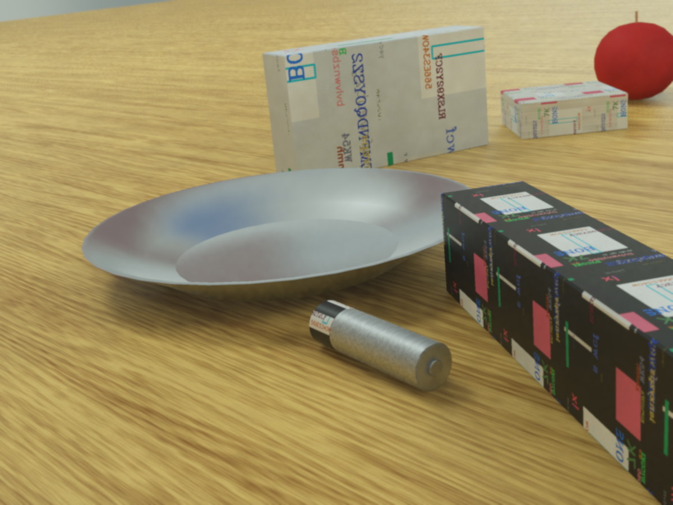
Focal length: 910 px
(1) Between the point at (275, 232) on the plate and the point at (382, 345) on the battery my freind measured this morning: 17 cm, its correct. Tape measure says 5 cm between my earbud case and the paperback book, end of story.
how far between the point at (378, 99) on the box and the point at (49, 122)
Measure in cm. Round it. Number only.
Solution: 46
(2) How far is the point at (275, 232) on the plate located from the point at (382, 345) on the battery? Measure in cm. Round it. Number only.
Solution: 17
